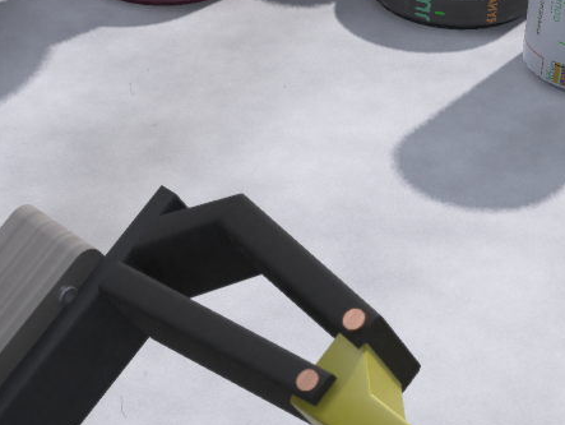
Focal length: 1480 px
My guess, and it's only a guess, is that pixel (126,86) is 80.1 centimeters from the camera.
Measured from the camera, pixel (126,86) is 65.4 centimeters away.
